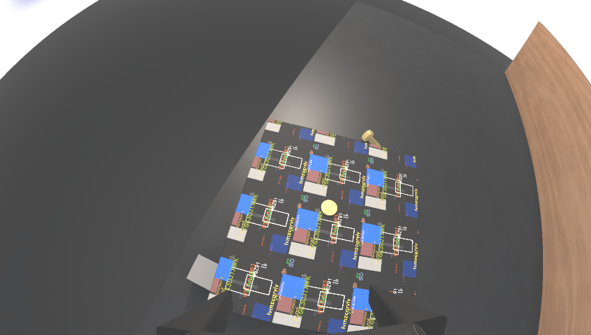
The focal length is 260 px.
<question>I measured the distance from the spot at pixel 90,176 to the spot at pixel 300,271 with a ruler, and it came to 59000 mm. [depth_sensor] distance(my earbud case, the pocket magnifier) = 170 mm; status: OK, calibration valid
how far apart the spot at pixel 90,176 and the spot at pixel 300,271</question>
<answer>That 59000 mm doesn't fit this picture. I'd estimate 1672 mm.</answer>
